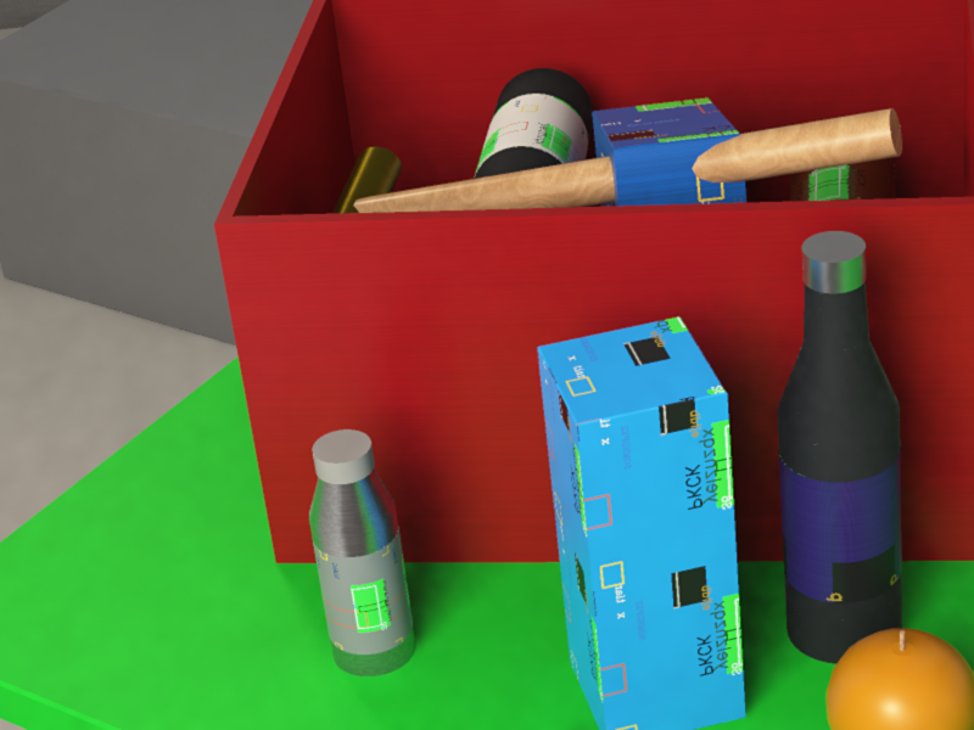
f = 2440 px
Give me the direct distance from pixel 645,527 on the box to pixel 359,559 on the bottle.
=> 16.9 cm
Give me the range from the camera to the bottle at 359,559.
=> 124.6 cm
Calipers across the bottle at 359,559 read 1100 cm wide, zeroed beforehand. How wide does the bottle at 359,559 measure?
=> It looks closer to 4.4 cm, so I'd double-check that 1100 cm.
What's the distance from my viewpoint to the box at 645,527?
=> 115.4 cm
